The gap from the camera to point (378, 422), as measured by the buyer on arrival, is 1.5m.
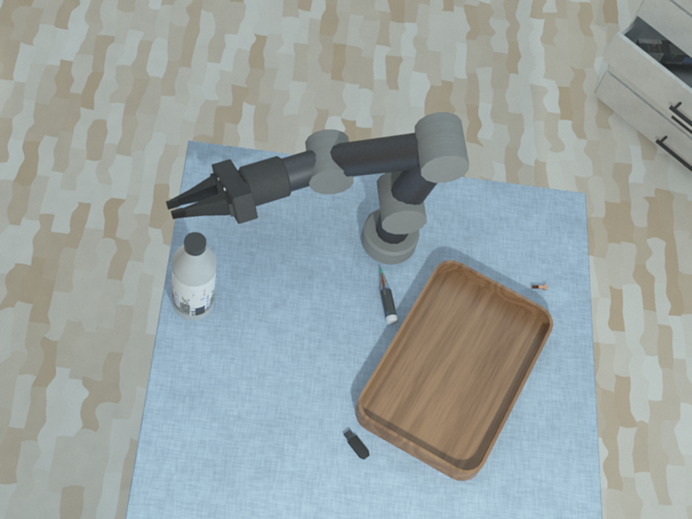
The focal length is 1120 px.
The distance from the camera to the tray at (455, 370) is 1.55m.
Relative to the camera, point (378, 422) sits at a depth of 1.5m.
